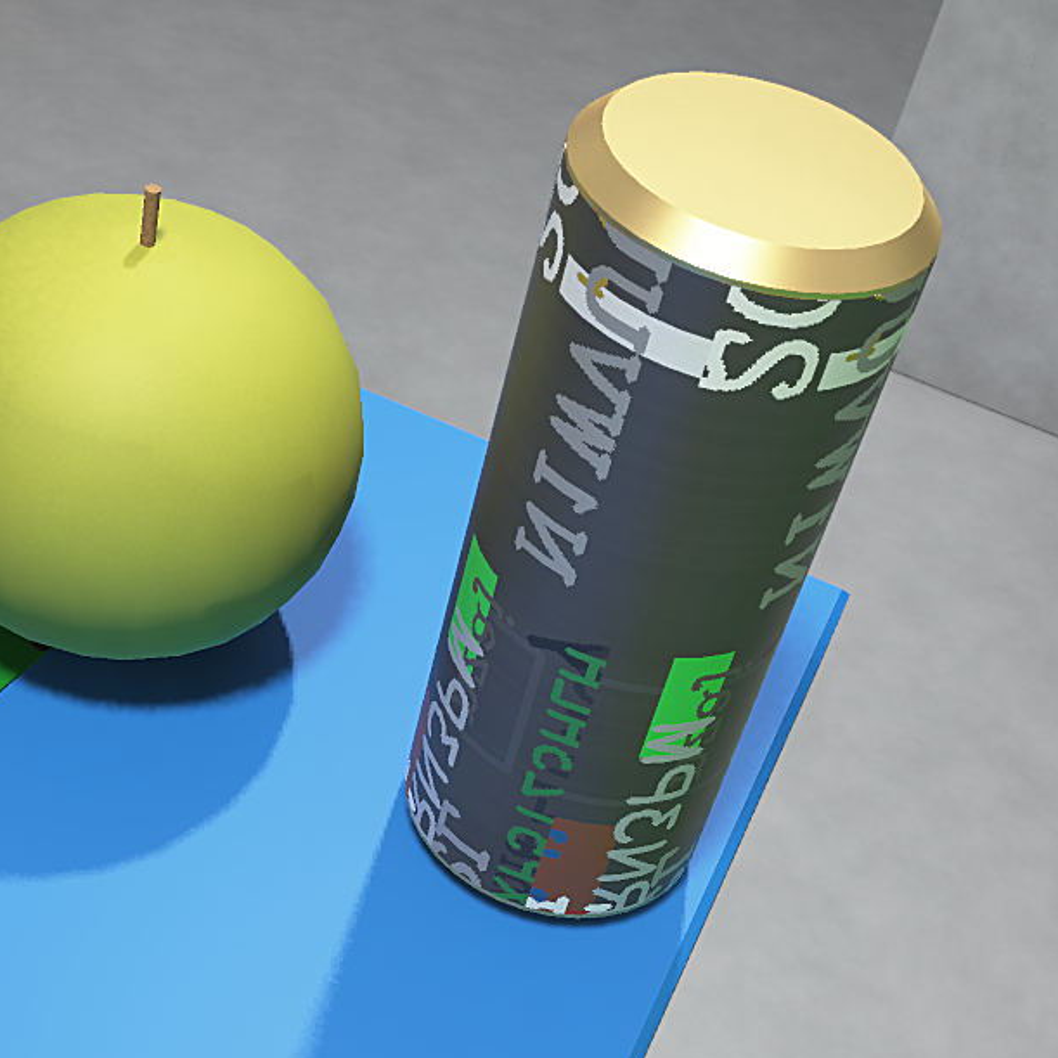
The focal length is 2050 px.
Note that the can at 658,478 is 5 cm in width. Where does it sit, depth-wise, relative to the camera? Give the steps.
True span: about 5.0 cm (your figure)
Edges: (485, 455), (819, 539)
Span in pixels = sqrt((819 - 485)^2 + (539 - 455)^2) = 344 px
Distance = focal length * true span / span in pixels = 2050 * 5.0 / 344 = 29.8 cm
